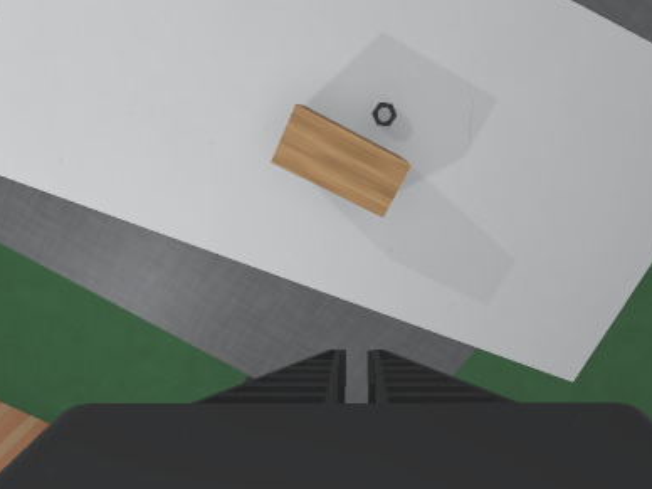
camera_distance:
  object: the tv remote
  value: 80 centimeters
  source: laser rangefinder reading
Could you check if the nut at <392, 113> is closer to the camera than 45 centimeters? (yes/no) yes
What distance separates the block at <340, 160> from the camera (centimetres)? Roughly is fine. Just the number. 34
